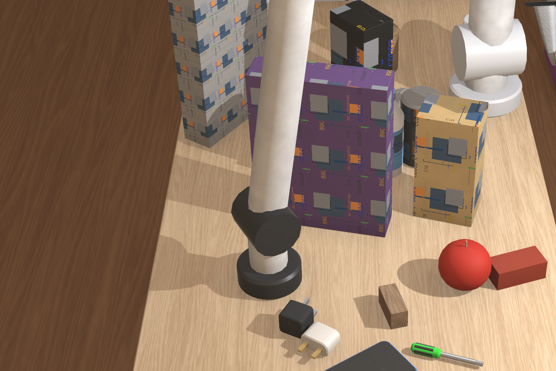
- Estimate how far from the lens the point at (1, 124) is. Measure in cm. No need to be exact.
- Approx. 335 cm
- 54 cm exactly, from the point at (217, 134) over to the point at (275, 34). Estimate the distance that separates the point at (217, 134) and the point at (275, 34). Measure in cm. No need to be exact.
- 54 cm
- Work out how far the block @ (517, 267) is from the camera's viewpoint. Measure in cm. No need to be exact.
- Approx. 156 cm
